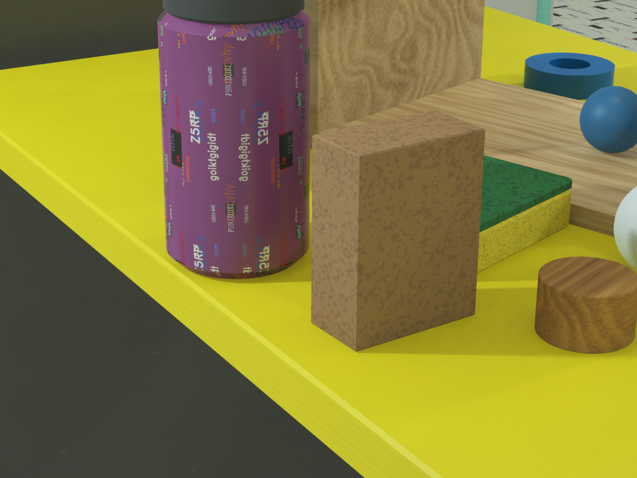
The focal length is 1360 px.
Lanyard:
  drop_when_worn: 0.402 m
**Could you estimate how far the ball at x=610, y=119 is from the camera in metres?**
around 0.853 m

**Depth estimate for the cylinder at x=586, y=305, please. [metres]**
around 0.634 m

